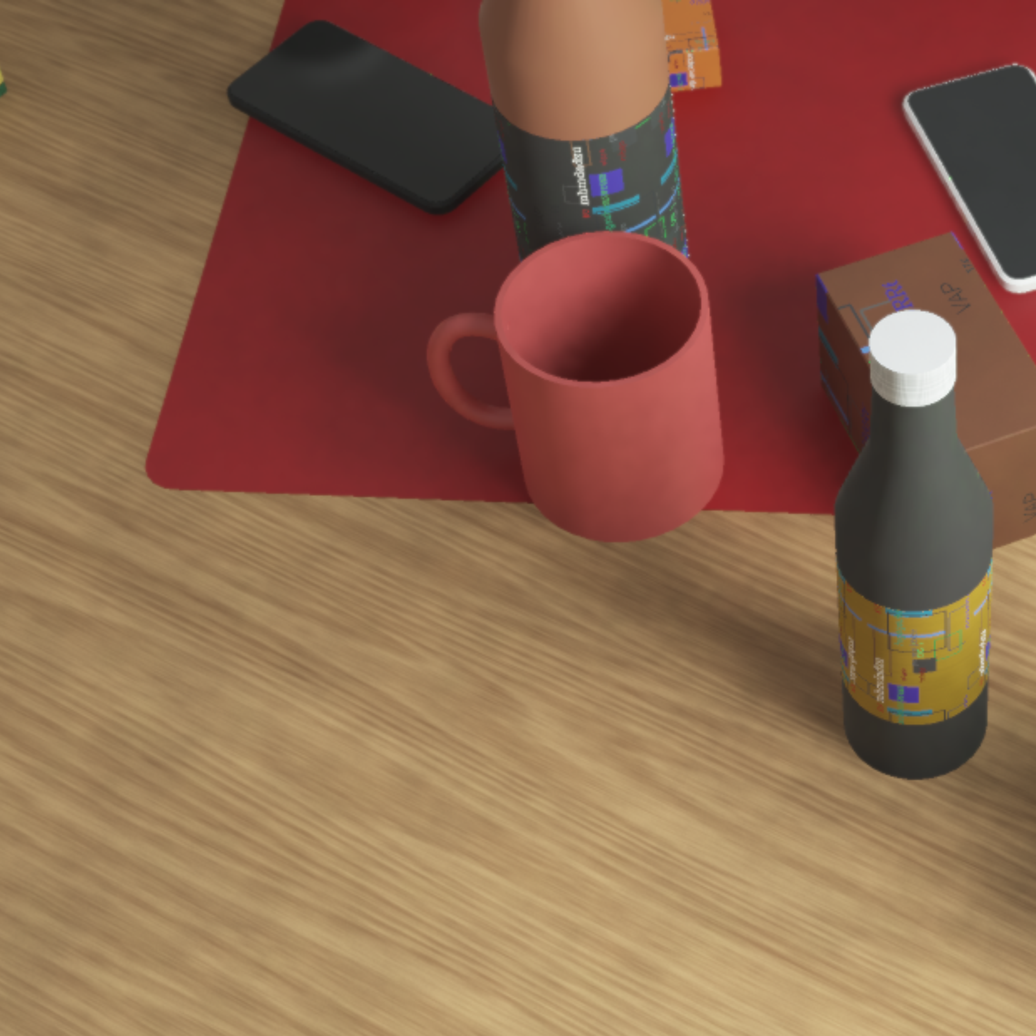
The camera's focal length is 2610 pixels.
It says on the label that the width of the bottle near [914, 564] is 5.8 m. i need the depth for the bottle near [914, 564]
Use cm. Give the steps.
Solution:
5.8 m can't be right, so I'll go by the picture.
Actual span ≈ 5.8 cm
Edge pixels: (835, 544), (991, 544)
Span in the image = 991 - 835 = 156 px
Distance from the camera = focal length * actual span / span in the image = 2610 * 5.8 / 156 = 97.0 cm
